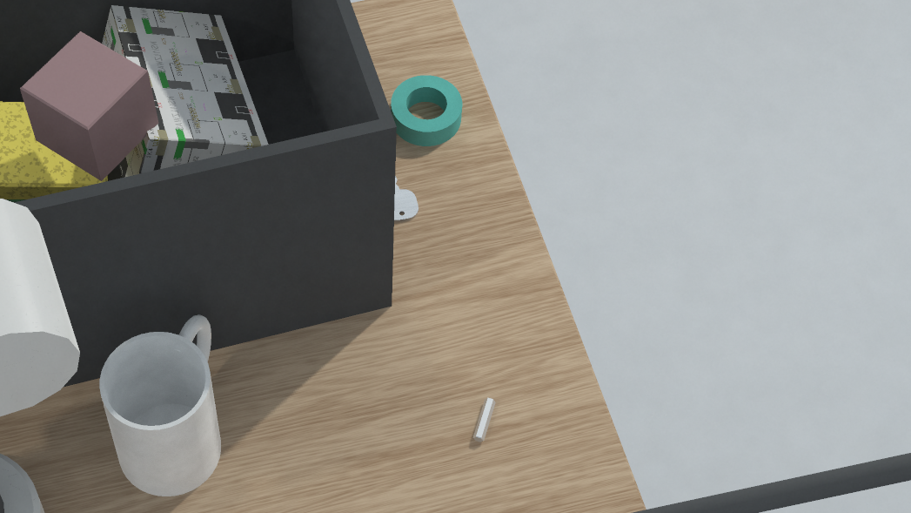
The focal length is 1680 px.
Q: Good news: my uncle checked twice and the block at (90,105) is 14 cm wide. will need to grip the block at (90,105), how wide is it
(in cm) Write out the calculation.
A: True size = 14.0 cm (from the question)
Answer: 14.0 cm
